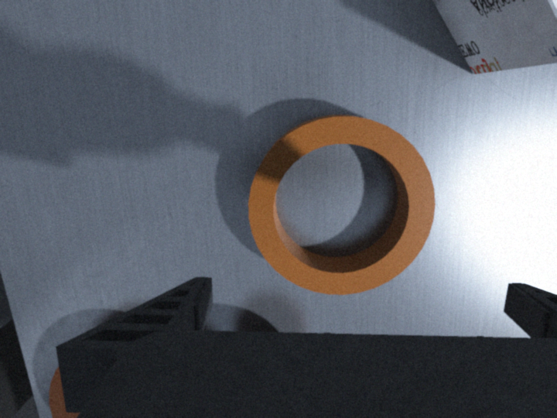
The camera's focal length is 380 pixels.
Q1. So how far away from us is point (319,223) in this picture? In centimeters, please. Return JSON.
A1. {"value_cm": 24.3}

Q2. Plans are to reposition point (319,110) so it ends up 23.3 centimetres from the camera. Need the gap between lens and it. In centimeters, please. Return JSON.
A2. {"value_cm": 22.4}

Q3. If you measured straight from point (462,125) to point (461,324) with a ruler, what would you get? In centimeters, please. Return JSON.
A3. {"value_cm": 13.3}

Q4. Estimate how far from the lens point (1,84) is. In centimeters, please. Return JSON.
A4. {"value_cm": 22.8}

